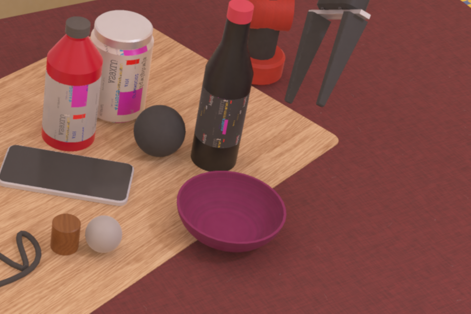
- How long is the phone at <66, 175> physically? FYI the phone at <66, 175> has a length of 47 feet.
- I think there's been a mix-up: it looks like 0.5 feet, not 47 feet.
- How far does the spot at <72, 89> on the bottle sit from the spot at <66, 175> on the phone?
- 0.3 feet.
